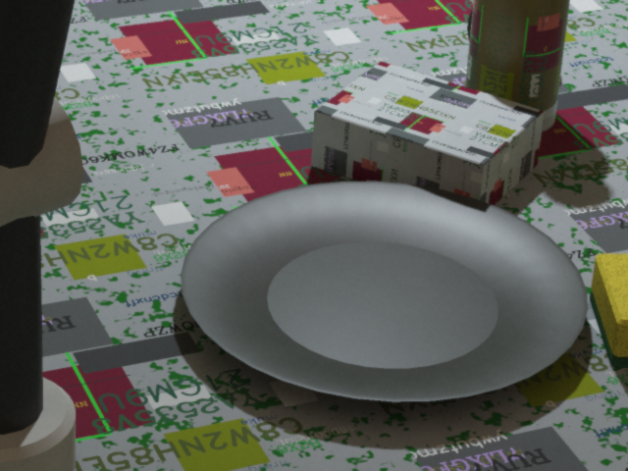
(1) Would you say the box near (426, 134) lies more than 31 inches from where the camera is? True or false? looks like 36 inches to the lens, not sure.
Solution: True
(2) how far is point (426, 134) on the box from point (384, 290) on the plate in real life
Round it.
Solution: 5 inches
